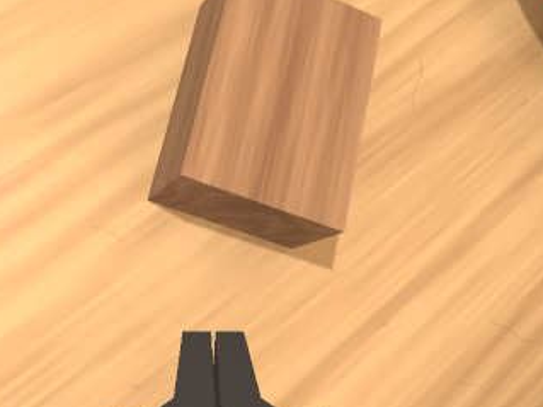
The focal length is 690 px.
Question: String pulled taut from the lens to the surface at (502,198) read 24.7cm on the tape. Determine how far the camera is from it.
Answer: 24.7cm

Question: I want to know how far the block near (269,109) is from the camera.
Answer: about 18cm

